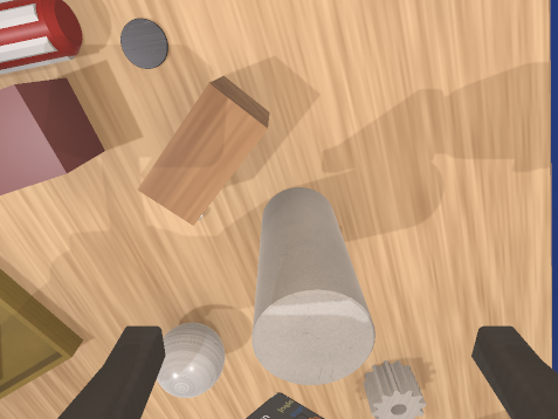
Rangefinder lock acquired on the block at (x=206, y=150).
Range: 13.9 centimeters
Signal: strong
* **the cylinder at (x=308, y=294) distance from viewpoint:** 10.7 centimeters.
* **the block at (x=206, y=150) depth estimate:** 13.9 centimeters.
